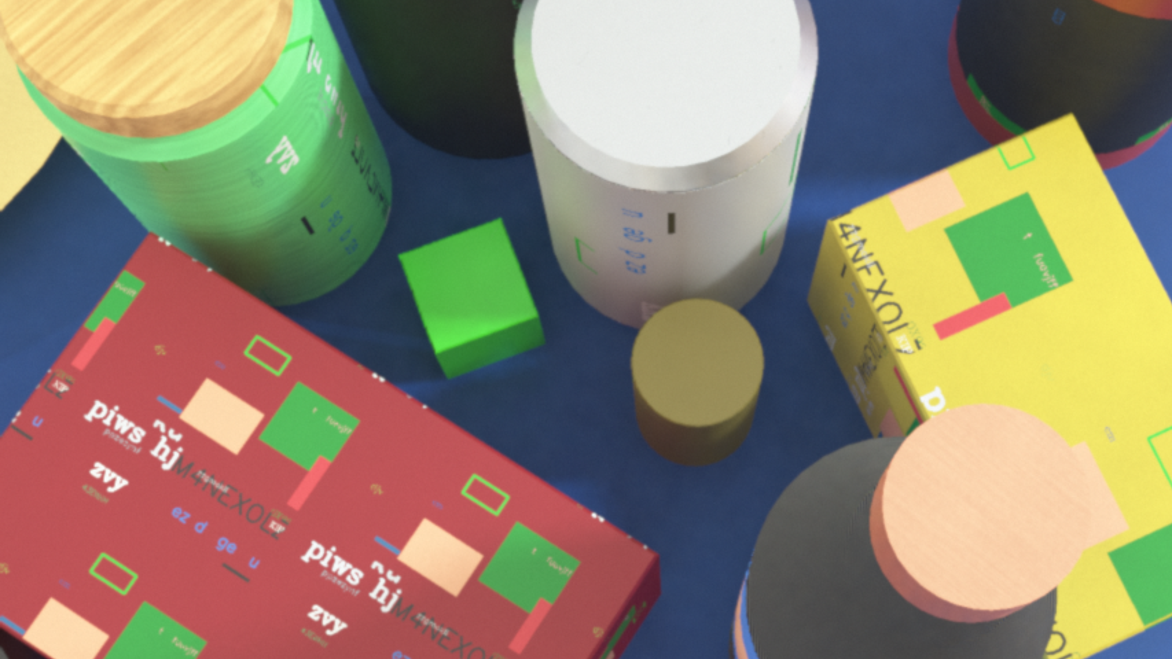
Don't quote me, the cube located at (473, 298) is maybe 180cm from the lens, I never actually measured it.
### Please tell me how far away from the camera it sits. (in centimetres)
46.8

